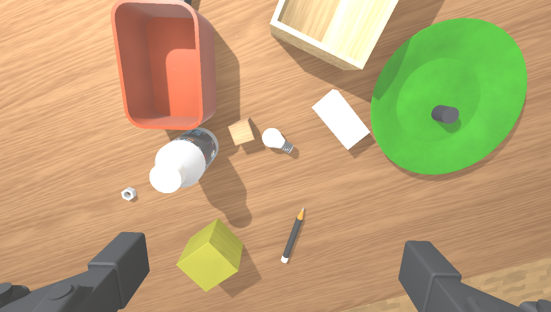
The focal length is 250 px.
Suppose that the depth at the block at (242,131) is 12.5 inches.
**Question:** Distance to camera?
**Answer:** 12.5 inches

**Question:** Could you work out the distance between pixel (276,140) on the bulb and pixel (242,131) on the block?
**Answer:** ~1.8 inches

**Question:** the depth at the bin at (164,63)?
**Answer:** ~12.4 inches

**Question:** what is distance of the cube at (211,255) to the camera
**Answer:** ~13.2 inches

